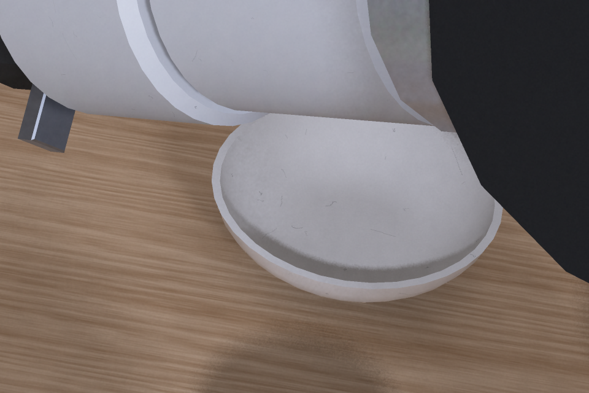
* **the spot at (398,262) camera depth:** 54.2 cm
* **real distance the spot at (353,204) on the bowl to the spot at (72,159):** 11.1 cm
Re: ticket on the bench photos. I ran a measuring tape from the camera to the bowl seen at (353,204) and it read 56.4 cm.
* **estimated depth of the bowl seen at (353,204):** 56.4 cm
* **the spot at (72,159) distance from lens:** 57.5 cm
